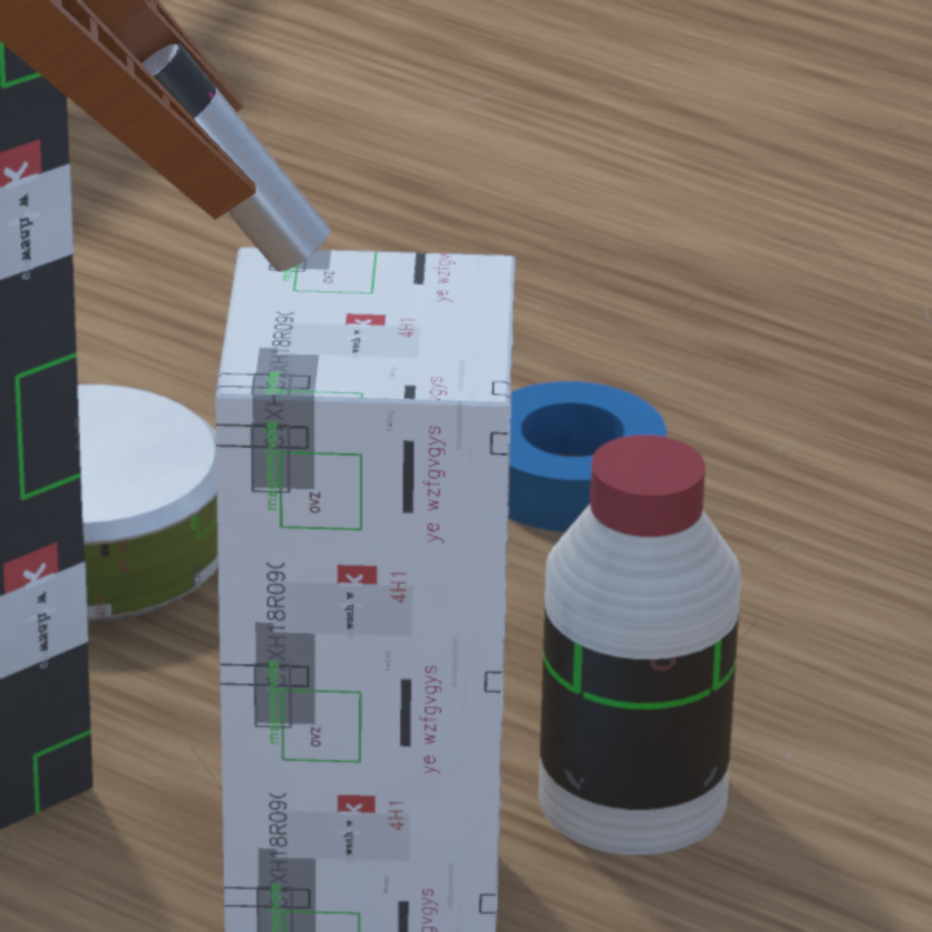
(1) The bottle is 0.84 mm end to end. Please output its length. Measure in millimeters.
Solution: Roughly 116 mm. The 0.84 mm figure must have the wrong number or unit.
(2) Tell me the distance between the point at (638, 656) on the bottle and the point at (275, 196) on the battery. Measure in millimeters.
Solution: 282 mm
